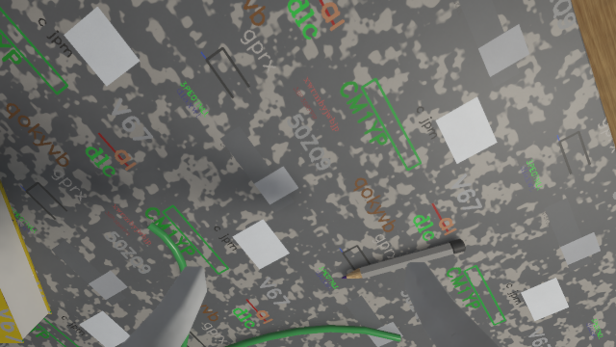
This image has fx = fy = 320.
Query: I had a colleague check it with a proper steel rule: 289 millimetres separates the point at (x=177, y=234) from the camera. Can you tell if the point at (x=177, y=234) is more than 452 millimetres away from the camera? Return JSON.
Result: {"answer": false}
